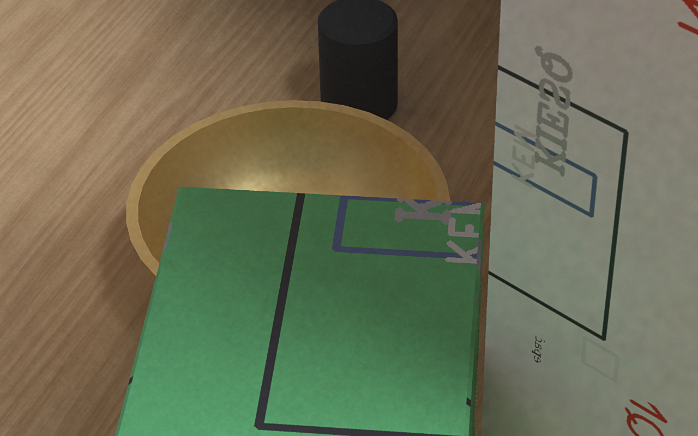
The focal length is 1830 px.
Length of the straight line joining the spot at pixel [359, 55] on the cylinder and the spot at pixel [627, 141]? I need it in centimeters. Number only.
21.5
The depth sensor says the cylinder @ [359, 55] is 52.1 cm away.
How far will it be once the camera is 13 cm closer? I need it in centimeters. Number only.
39.1
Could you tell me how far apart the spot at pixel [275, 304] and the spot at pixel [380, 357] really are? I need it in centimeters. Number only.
2.6
